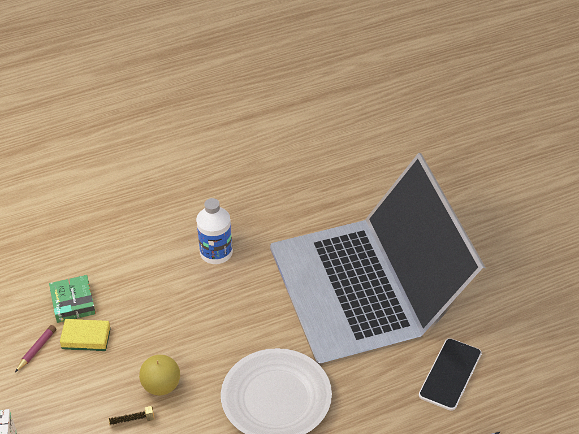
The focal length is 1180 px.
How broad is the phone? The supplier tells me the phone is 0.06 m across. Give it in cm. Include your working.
True span = 6.0 cm (your figure)
No estimate is needed, so the answer is 6.0 cm.
